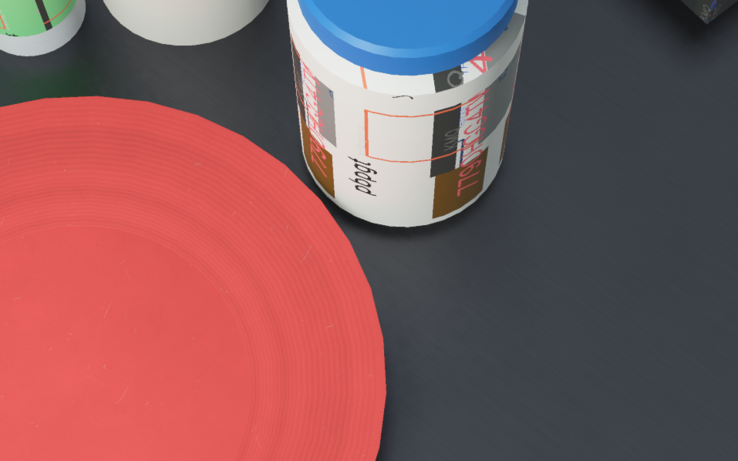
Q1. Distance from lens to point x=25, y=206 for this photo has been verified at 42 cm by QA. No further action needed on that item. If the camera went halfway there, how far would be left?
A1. That would be 21 cm.

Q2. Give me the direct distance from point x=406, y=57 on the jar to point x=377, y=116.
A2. Straight line: 2.6 cm.

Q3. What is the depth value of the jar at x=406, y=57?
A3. That's 33.9 cm.

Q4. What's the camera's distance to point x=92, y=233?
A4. It's 41.9 cm away.

